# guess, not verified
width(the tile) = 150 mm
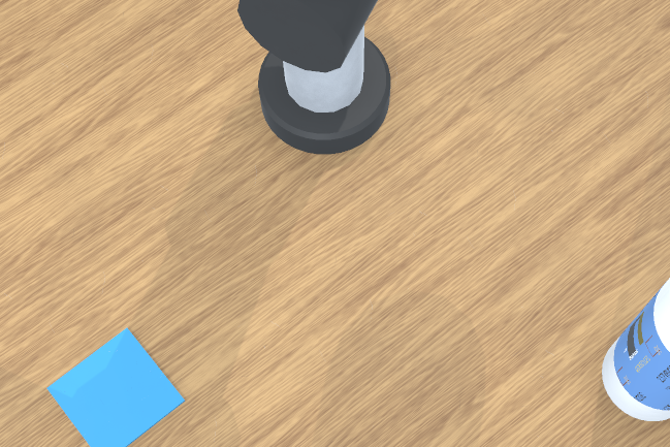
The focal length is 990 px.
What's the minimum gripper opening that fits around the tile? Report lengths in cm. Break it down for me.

Depth ≈ 81.6 cm
Edge pixels: (76, 425), (155, 364)
Span in pixels = √((155 − 76)² + (425 − 364)²) = 100 px
Physical span = depth × span in pixels / focal length = 81.6 × 100 / 990 = 8.2 cm
